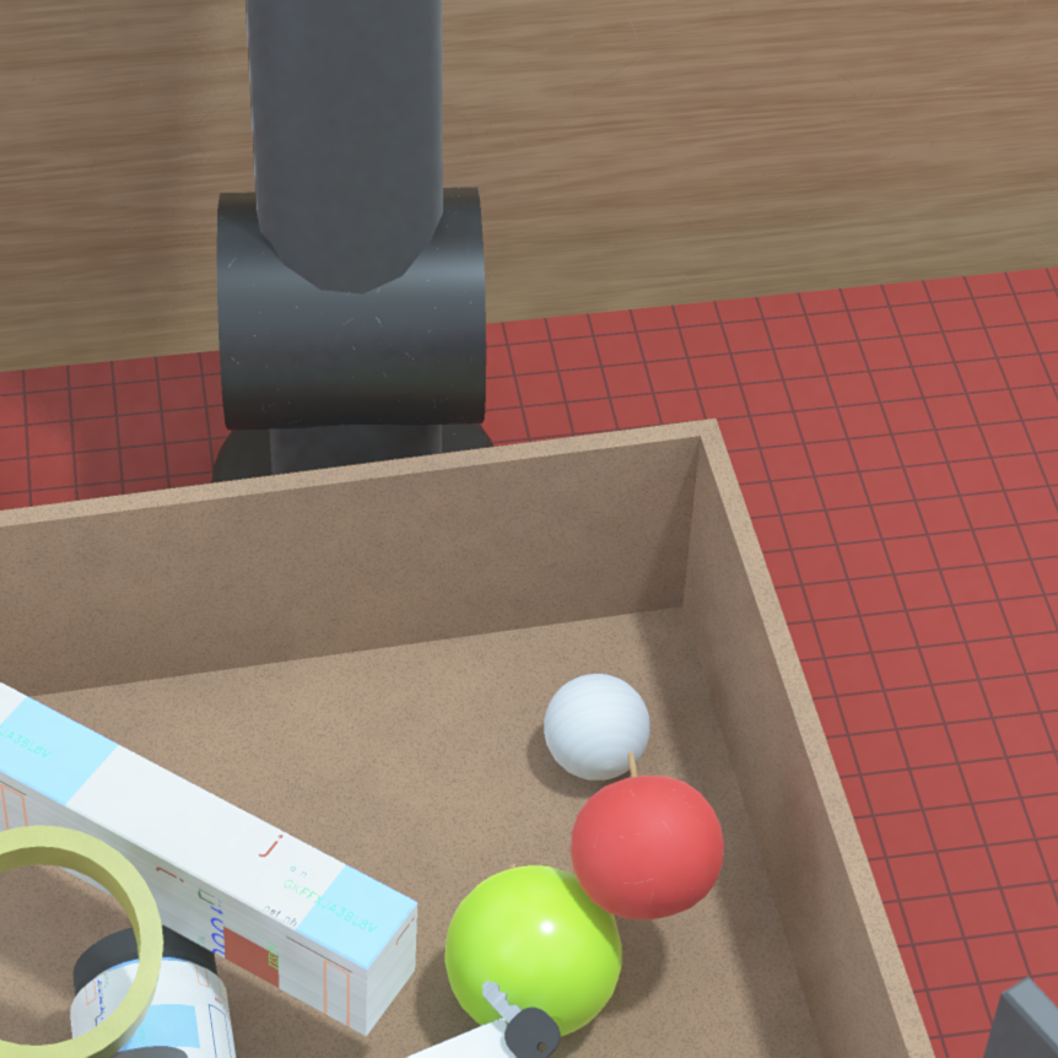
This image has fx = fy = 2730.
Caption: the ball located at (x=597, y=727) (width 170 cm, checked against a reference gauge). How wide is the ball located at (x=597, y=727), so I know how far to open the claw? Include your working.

170 cm can't be right, so I'll go by the picture.
Distance from the camera ≈ 119.7 cm
Endpoints: (544, 727), (648, 727)
Apparent size = 648 - 544 = 104 px
Actual size = distance from the camera × apparent size / focal length = 119.7 × 104 / 2730 = 4.6 cm
